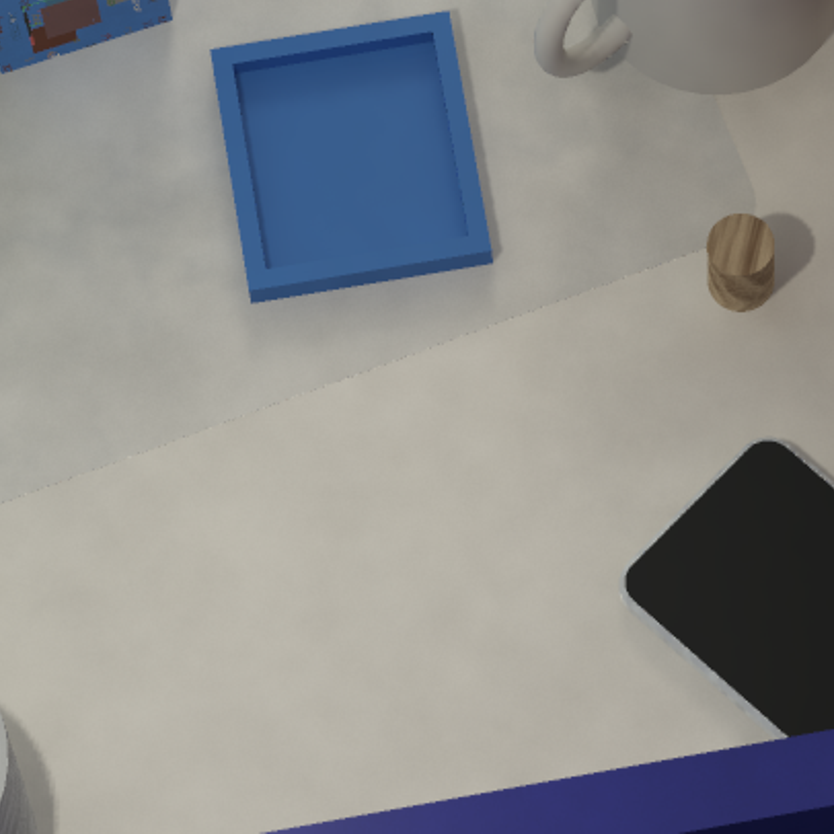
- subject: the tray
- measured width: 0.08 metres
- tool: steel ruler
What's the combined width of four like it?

0.32 metres.

